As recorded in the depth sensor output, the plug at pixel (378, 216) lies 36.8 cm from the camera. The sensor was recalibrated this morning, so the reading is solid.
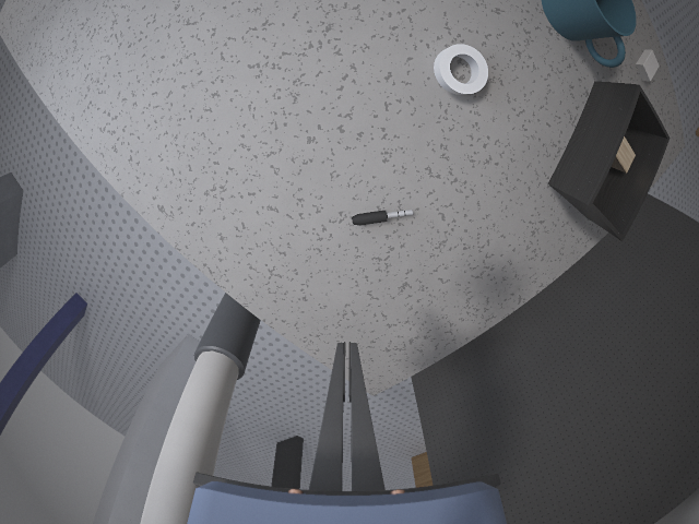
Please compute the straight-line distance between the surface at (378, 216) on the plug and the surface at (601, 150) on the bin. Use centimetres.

33.4 cm

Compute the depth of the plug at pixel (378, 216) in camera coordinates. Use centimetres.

Depth: 36.8 cm.

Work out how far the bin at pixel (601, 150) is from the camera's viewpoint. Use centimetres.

25.9 cm.

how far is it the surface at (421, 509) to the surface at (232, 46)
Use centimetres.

43.8 cm

